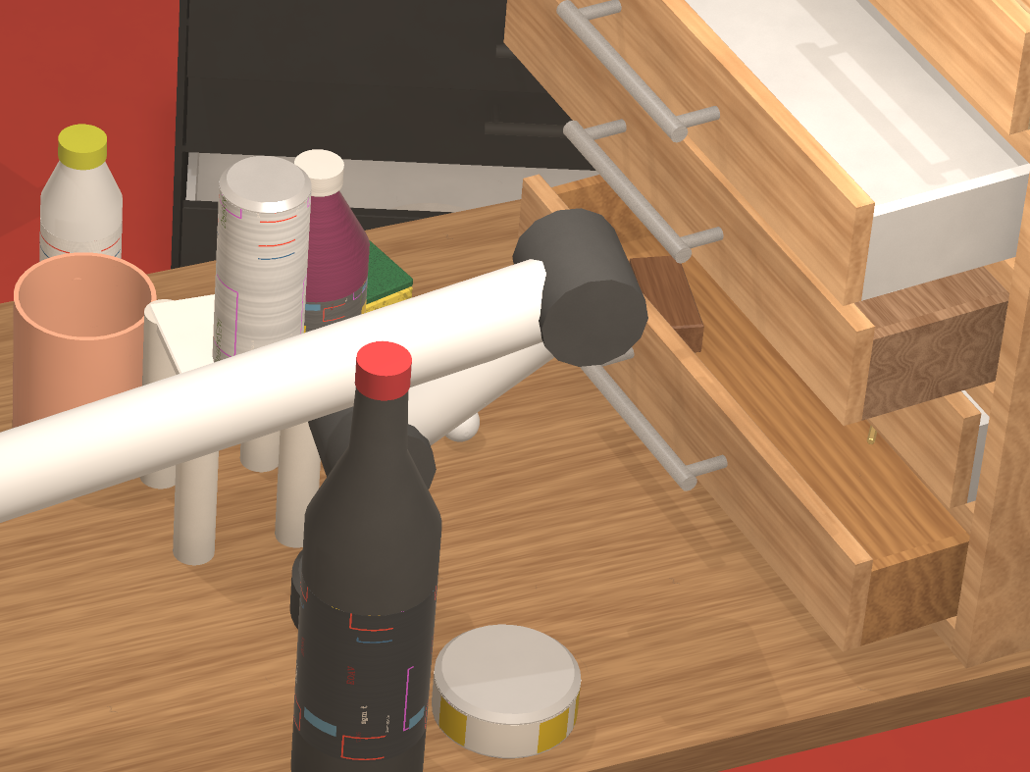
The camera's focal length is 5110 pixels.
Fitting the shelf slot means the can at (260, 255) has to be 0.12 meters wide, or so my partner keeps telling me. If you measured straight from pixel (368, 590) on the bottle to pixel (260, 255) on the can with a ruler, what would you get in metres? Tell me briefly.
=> Roughly 0.24 meters.
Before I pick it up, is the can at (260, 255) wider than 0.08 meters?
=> nope
